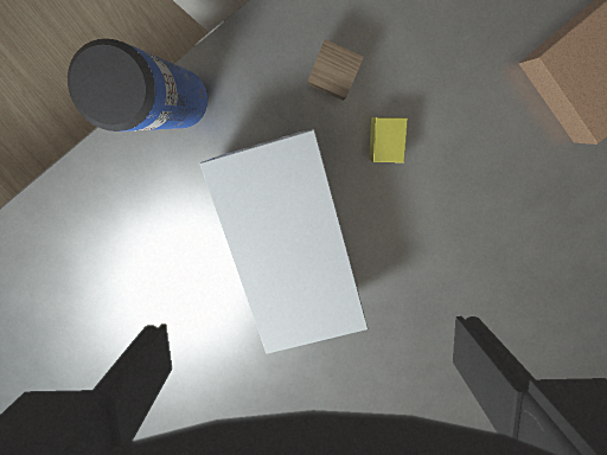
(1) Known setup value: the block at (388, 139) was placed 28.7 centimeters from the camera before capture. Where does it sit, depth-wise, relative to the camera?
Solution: 28.7 centimeters
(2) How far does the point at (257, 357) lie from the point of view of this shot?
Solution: 36.4 centimeters
